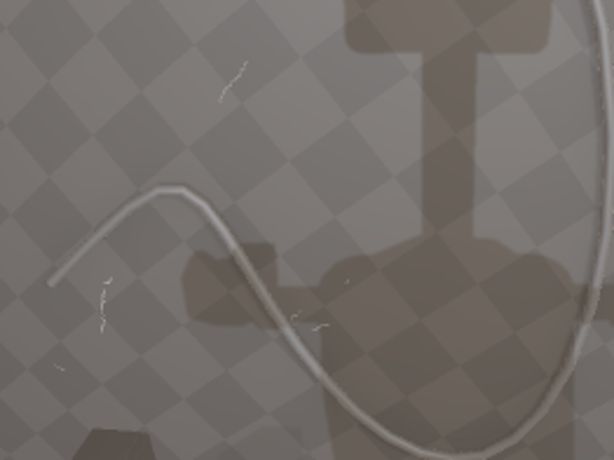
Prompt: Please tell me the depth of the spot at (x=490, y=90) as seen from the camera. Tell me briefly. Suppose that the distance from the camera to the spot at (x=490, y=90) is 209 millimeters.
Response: It's 209 millimeters away.

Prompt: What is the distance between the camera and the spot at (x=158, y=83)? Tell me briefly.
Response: 222 millimeters from the camera.

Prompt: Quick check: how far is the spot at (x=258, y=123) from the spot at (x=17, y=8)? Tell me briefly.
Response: I get 85 millimeters.

